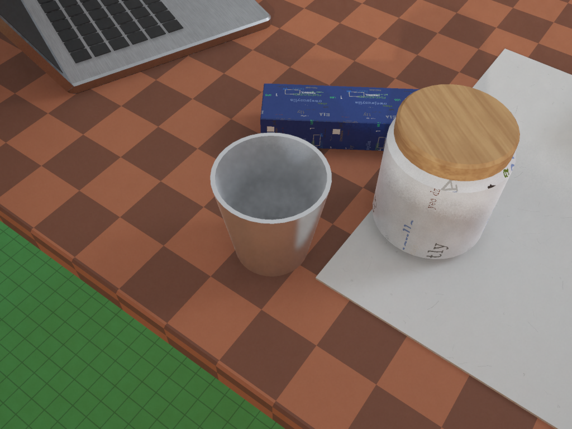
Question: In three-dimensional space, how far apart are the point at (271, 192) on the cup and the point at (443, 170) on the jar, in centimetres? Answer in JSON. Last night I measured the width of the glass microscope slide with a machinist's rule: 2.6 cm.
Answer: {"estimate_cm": 13.2}

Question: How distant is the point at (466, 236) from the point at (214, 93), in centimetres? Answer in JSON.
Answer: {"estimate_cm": 26.8}

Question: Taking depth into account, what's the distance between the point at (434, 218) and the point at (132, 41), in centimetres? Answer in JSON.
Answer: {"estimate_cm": 35.2}

